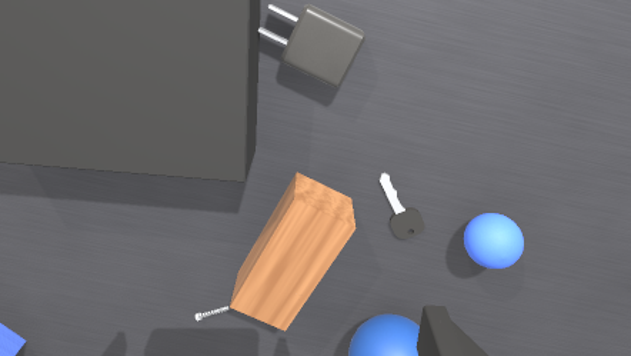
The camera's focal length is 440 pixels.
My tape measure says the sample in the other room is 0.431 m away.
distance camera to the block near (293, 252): 0.252 m
